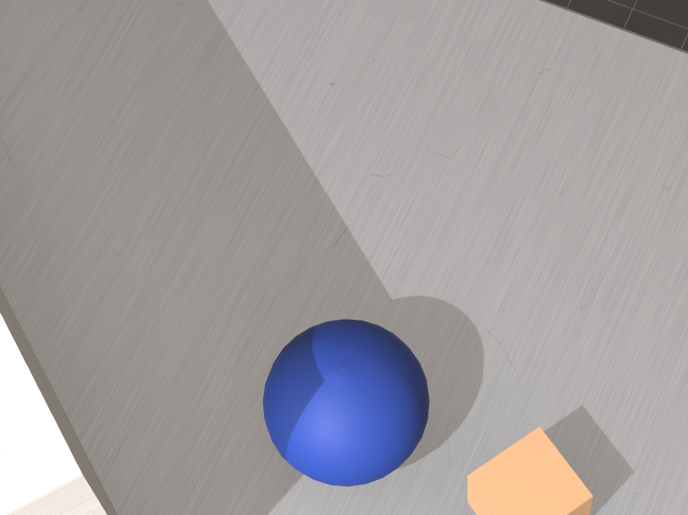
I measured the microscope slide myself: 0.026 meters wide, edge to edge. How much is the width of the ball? 0.042 meters
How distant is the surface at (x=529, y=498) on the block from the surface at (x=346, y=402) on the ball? 0.052 meters
